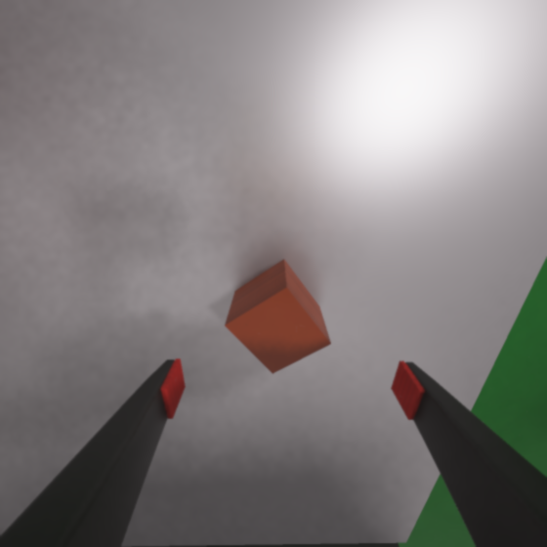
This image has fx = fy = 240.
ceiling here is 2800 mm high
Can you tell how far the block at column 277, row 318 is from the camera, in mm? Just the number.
128
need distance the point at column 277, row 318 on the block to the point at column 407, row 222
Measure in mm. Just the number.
98
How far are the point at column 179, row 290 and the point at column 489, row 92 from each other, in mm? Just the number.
205
